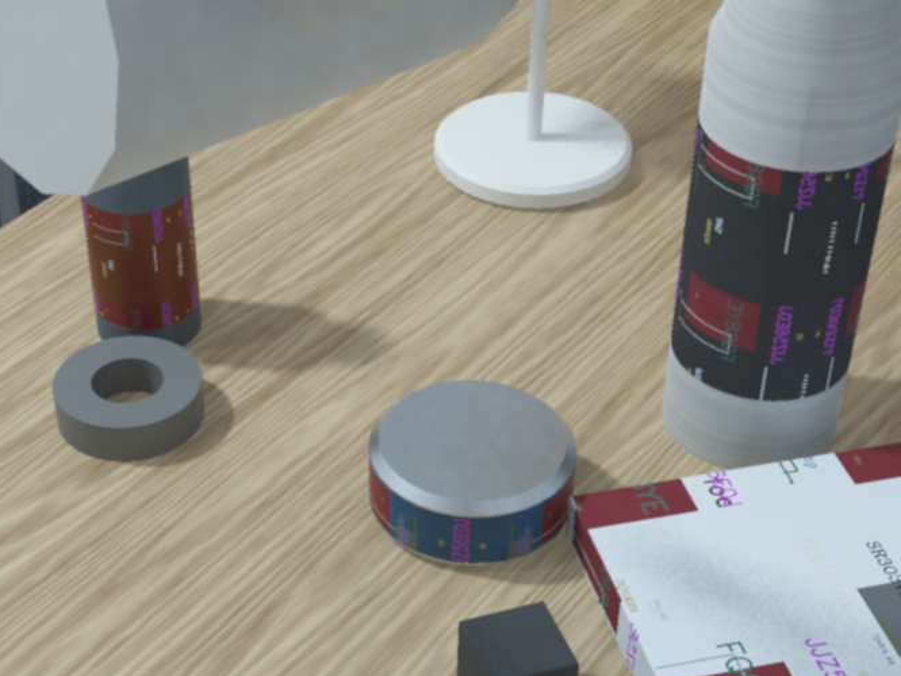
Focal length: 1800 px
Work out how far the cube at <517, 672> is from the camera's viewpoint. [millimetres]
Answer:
634
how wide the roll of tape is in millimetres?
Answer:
64
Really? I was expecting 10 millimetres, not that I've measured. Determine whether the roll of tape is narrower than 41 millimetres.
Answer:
No
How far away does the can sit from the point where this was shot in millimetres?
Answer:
716
